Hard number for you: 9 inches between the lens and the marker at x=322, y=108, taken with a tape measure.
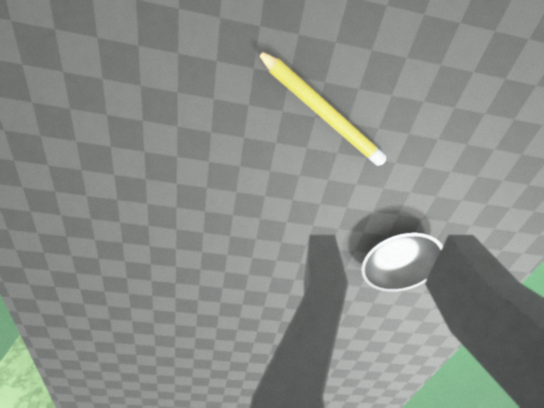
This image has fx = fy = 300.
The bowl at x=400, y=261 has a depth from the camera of 13 inches.
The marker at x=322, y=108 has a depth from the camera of 9 inches.
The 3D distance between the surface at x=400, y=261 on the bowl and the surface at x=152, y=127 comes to 11 inches.
